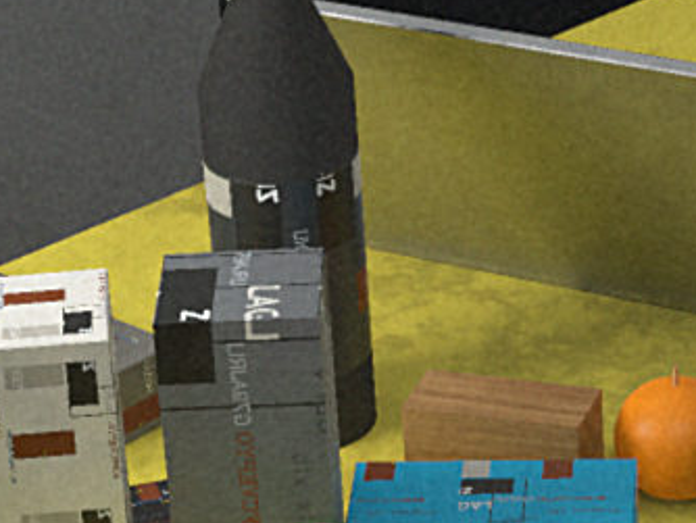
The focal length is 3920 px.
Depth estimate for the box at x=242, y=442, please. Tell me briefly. I'd estimate 5.5 ft.
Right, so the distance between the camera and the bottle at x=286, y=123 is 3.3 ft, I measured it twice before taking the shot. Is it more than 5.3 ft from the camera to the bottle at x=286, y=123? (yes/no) No.
